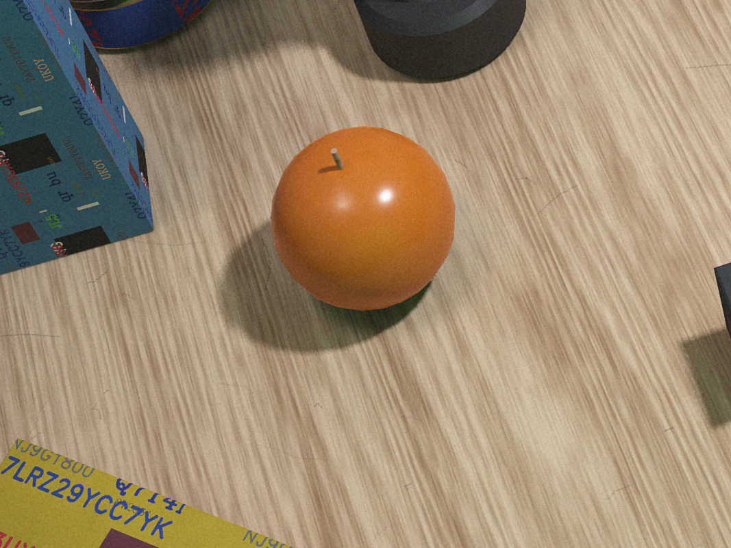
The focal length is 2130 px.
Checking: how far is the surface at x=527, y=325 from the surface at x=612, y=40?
about 0.143m

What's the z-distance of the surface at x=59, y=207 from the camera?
about 0.874m

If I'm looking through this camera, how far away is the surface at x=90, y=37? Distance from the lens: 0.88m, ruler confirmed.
0.88m

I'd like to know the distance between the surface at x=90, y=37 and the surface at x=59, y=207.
about 0.104m

